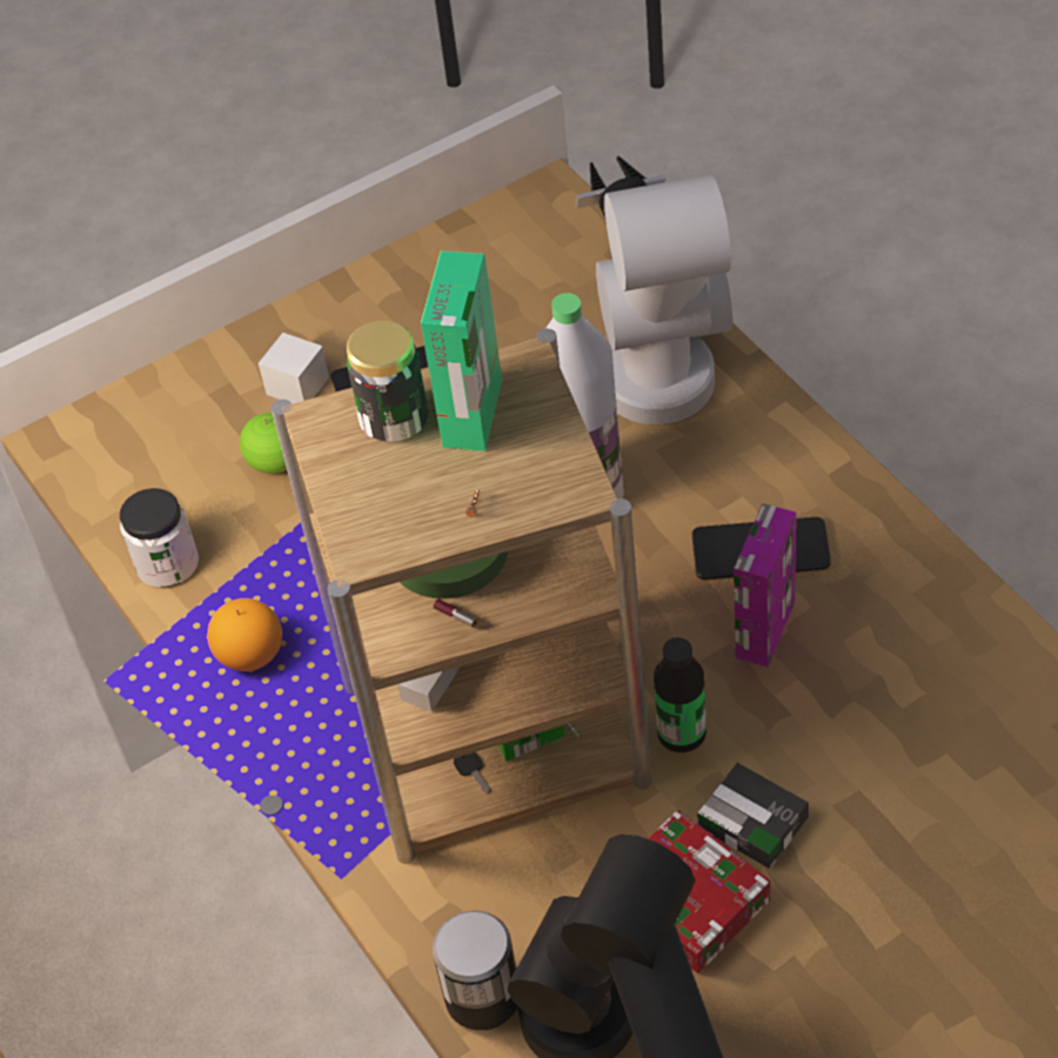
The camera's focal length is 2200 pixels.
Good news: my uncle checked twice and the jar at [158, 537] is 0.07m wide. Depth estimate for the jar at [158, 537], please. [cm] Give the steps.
Real size = 7.0 cm (from the question)
Opposite edges: (128, 547), (188, 527)
Apparent size = sqrt((188 - 128)^2 + (547 - 527)^2) = 63 px
Depth = focal length * real size / apparent size = 2200 * 7.0 / 63 = 244.4 cm
